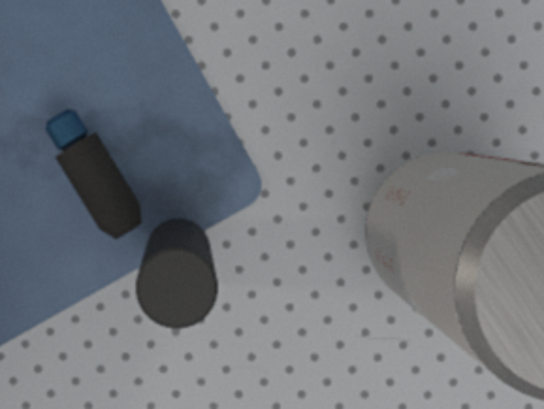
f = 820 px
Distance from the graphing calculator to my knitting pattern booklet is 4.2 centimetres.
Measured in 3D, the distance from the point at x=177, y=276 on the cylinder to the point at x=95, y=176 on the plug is 7.4 centimetres.
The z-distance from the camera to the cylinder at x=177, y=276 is 26.6 centimetres.
